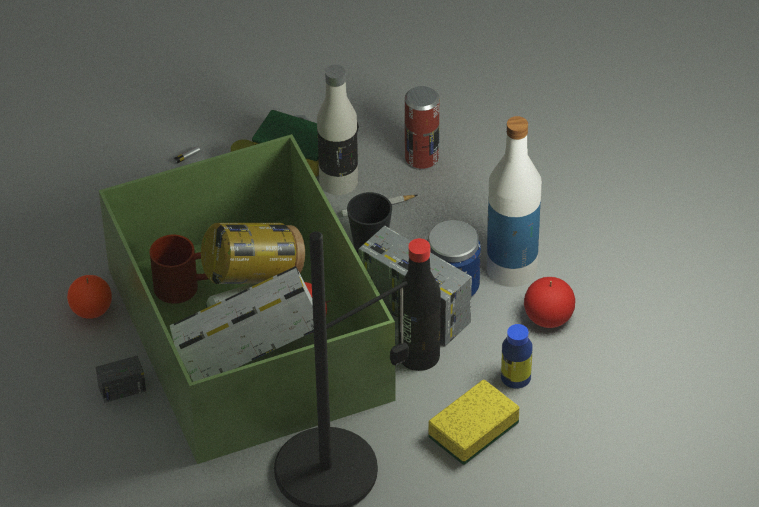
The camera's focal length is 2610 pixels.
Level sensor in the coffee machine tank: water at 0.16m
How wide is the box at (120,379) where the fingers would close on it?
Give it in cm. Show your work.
Distance ≈ 370.6 cm
Edges: (98, 385), (143, 372)
Size in pixels = √((143 − 98)² + (385 − 372)²) = 47 px
Physical size = distance × size in pixels ÷ focal length = 370.6 × 47 ÷ 2610 = 6.7 cm
